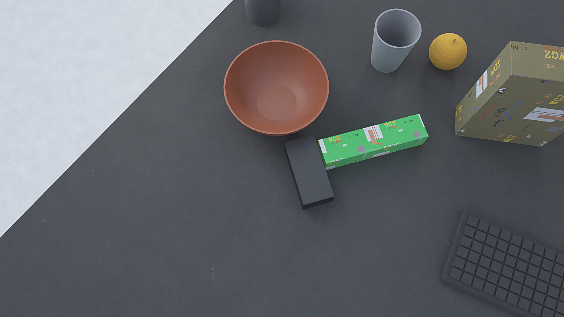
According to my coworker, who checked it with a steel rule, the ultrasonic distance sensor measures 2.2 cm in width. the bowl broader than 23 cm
No
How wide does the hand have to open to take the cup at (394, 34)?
11.3 cm
